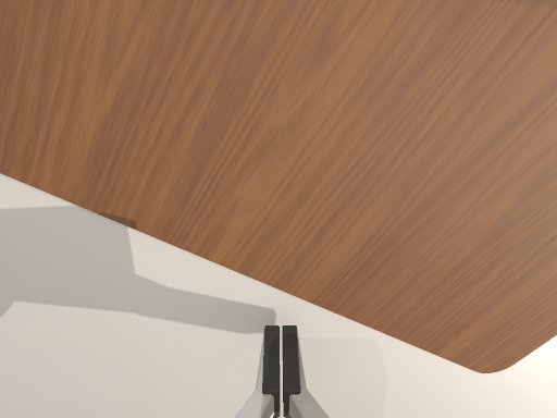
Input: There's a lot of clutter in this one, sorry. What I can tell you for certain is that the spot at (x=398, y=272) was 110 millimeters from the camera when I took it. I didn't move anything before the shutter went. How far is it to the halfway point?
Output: 55 millimeters
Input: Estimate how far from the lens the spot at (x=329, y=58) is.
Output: 77 millimeters
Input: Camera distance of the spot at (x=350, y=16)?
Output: 73 millimeters
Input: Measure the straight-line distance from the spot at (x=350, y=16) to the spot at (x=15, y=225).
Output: 97 millimeters
